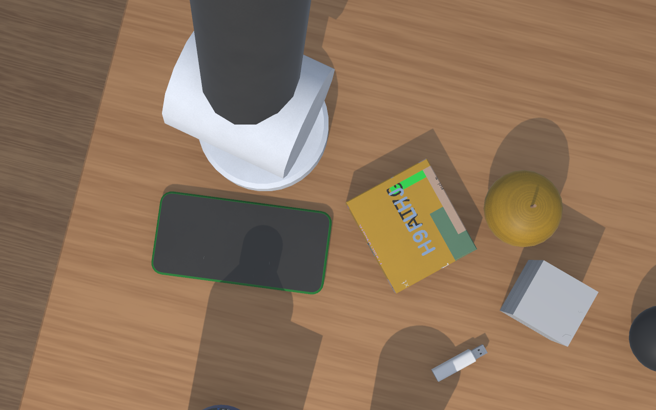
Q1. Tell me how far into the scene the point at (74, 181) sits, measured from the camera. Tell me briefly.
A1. Roughly 147.1 centimetres.

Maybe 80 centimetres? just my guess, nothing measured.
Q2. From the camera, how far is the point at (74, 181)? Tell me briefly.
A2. Approximately 147.1 centimetres.

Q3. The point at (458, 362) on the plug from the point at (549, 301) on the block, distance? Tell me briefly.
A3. About 9.6 centimetres, straight-line.

